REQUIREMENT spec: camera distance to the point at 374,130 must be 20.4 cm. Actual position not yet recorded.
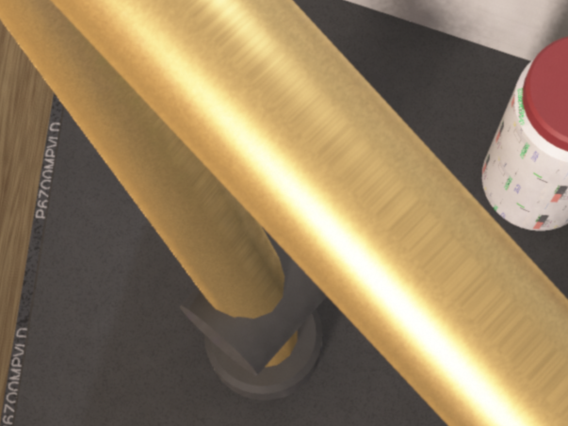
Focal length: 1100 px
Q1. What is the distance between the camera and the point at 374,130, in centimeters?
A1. 25.2

